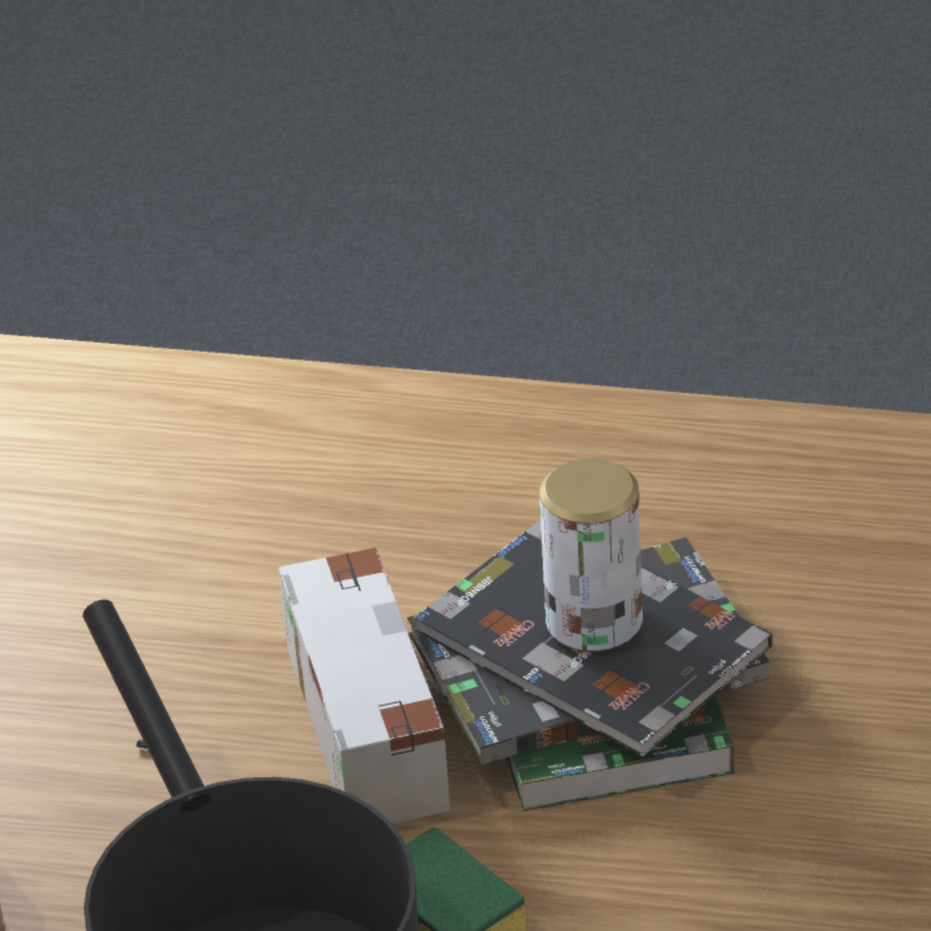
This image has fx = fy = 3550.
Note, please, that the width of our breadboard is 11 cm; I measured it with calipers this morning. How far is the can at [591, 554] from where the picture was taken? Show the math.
Real span ≈ 6.5 cm
Endpoints: (544, 557), (640, 552)
Apparent span = √((640 − 544)² + (557 − 552)²) = 96 px
Distance from the camera = focal length × real span / apparent span = 3550 × 6.5 / 96 = 240.4 cm
